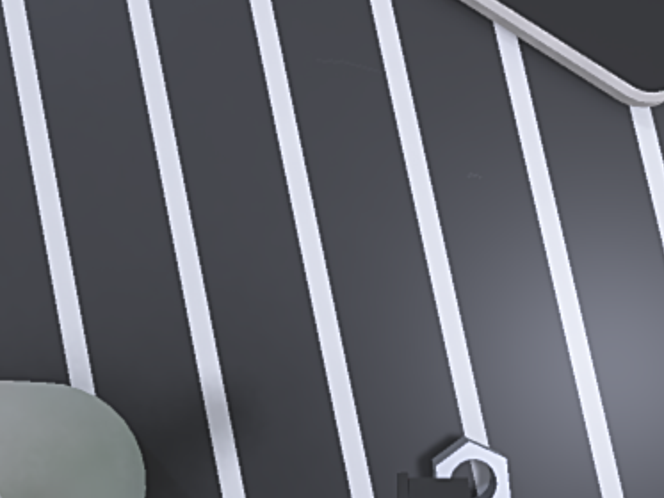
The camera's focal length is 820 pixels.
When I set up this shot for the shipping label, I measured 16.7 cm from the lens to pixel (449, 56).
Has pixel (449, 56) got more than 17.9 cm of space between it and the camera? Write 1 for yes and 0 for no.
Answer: 0
